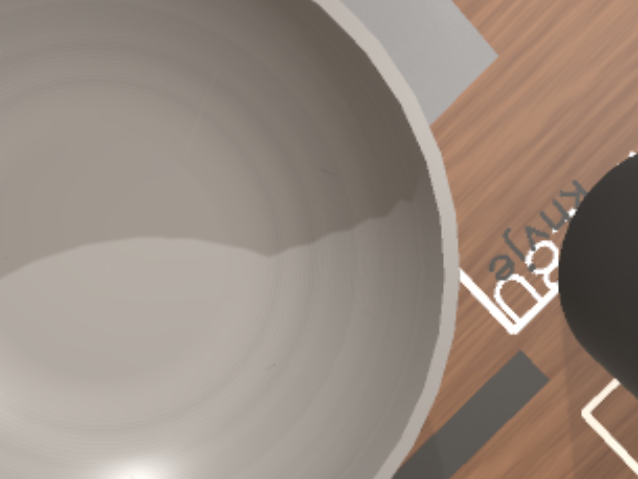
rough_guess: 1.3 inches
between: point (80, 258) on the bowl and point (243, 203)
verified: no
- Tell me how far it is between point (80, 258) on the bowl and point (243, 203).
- Around 1.4 inches.
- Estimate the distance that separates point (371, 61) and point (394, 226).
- Around 1.4 inches.
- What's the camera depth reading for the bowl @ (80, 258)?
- Around 7.5 inches.
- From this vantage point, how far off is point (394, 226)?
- Around 7.2 inches.
